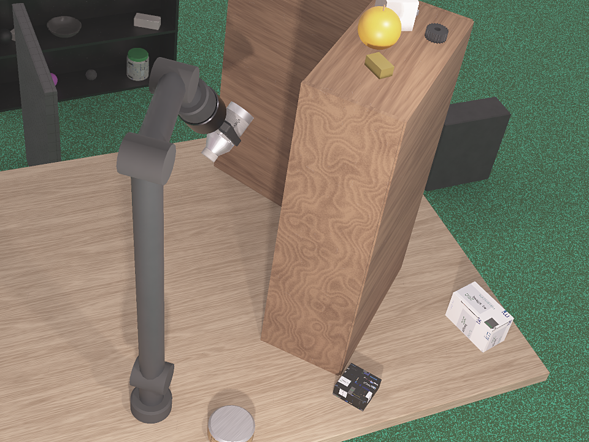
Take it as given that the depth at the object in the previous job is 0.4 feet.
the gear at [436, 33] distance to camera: 5.2 feet
